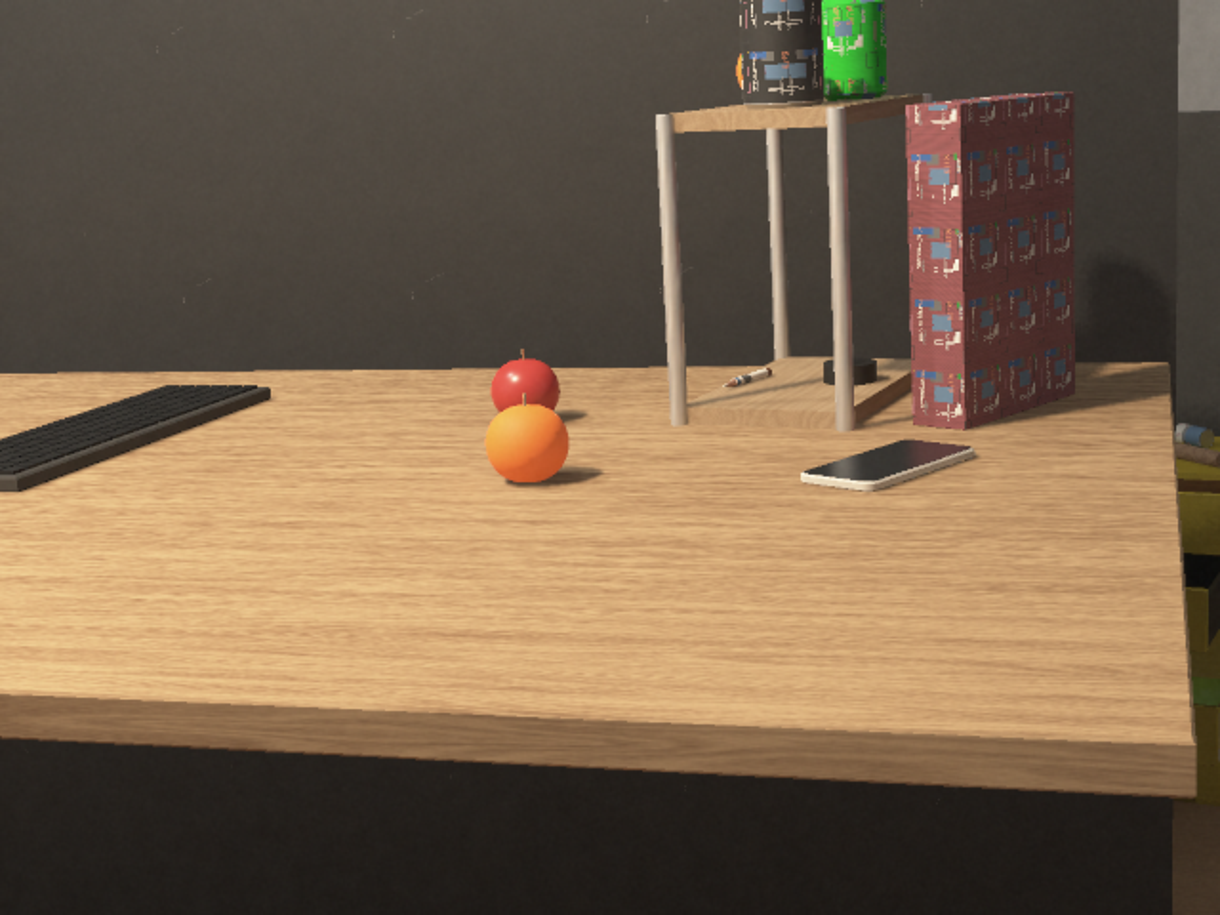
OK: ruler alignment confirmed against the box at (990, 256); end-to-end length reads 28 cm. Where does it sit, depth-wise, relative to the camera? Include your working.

Real size: about 28.0 cm (your figure)
Edges: (988, 97), (996, 418)
Size in pixels = sqrt((996 - 988)^2 + (418 - 97)^2) = 321 px
Focal length: about 1890 px
Depth = focal length * real size / size in pixels = 1890 * 28.0 / 321 = 164.9 cm
